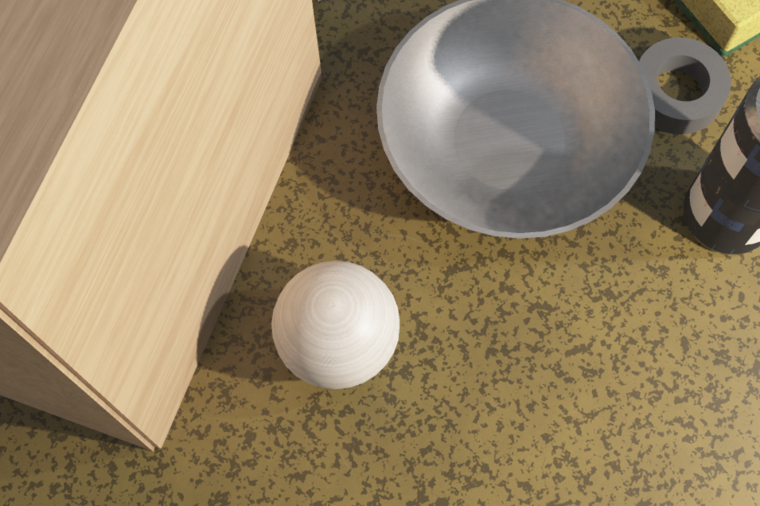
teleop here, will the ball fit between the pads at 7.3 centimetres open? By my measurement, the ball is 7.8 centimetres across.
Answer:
no
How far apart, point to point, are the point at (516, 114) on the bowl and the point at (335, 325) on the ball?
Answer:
about 23.2 centimetres
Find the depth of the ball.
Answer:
about 66.1 centimetres
